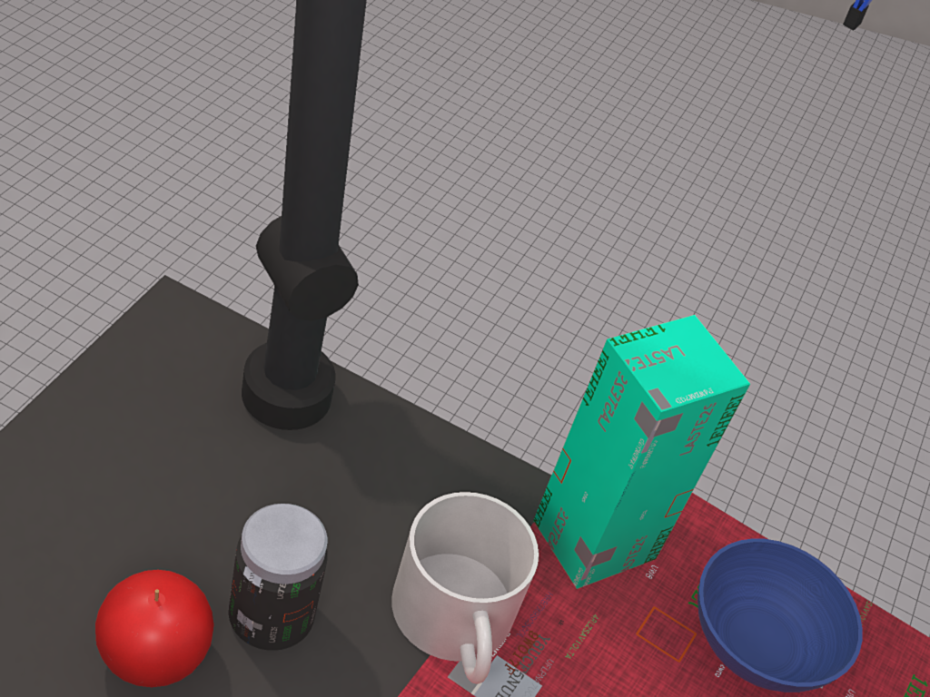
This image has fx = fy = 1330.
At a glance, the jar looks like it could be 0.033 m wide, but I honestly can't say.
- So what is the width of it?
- 0.058 m
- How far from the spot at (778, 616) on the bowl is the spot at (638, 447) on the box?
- 0.228 m
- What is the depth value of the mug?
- 0.987 m
